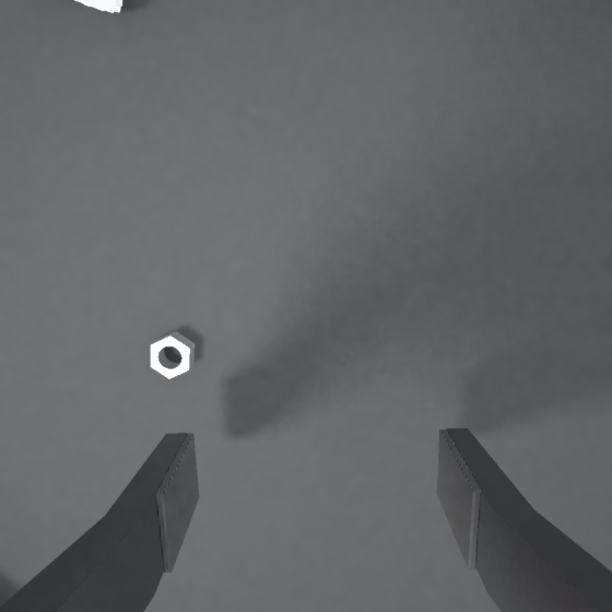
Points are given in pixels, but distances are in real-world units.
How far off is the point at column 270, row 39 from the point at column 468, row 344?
approximately 87 mm

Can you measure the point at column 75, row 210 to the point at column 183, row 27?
approximately 50 mm

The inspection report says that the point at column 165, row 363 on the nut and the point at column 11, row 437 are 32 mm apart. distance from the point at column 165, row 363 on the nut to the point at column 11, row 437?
32 mm

